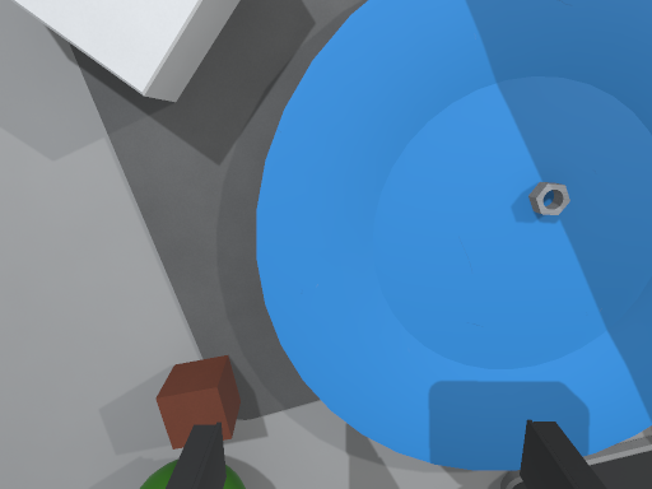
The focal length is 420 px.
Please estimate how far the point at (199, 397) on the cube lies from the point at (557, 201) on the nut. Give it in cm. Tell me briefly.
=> ~17.2 cm
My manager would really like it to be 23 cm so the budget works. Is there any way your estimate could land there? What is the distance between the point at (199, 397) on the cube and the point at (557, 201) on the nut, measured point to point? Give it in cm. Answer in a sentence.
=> I get 17.2 cm.
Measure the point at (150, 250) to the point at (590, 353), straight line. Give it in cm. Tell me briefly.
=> ~21.1 cm
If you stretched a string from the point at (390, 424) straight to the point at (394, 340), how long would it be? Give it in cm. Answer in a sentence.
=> It comes to 4 cm.
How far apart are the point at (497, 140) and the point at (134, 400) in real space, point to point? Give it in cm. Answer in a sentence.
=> My estimate is 20.6 cm.
